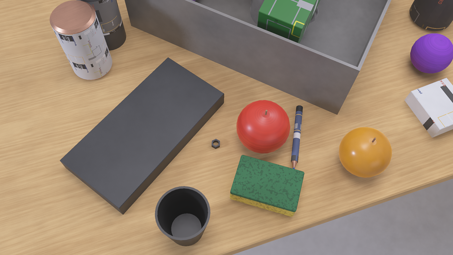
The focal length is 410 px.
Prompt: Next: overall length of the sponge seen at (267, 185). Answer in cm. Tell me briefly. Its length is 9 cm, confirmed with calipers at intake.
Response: 9 centimeters.

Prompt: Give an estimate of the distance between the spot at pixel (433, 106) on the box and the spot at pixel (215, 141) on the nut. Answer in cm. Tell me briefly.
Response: 33.2 centimeters

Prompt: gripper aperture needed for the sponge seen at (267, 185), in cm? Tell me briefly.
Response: 6.2 centimeters wide.

